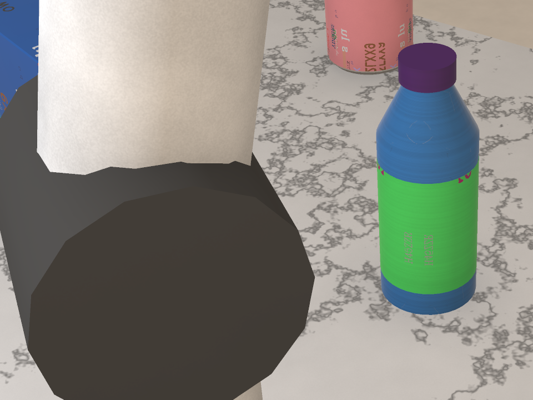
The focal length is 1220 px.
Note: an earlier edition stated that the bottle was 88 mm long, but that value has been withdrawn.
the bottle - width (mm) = 54
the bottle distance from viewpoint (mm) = 635
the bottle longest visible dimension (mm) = 155
